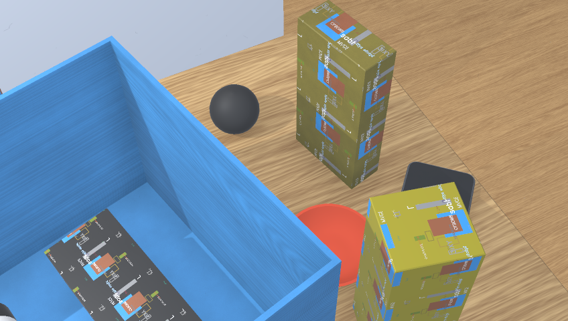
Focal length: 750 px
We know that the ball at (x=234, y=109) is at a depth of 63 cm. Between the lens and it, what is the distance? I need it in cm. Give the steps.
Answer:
Distance from the camera = 63.0 cm, as given
There's nothing to calculate: the depth is 63.0 cm.
